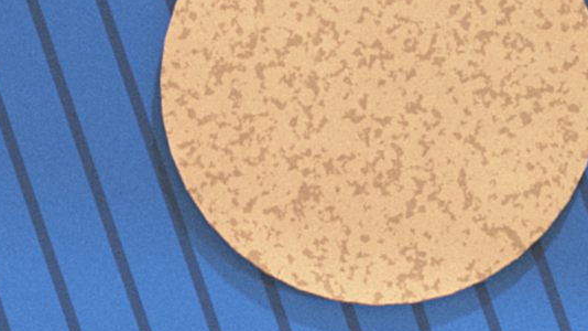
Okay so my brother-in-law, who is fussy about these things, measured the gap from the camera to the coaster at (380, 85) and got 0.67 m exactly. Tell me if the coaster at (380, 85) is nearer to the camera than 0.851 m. yes
